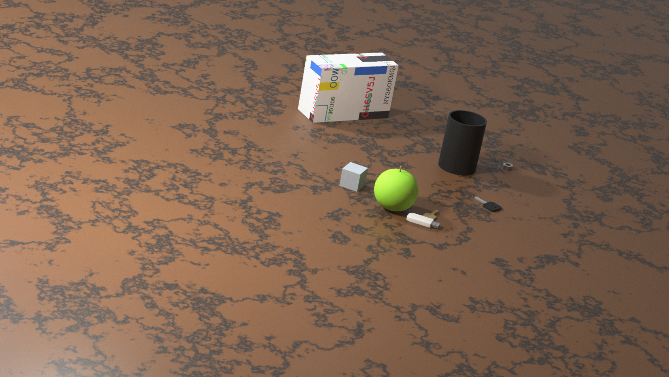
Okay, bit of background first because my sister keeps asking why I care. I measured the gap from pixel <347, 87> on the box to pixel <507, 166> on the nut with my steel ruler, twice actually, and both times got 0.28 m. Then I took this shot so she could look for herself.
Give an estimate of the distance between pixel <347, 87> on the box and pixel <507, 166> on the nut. 0.28 m
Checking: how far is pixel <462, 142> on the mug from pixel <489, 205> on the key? around 0.12 m
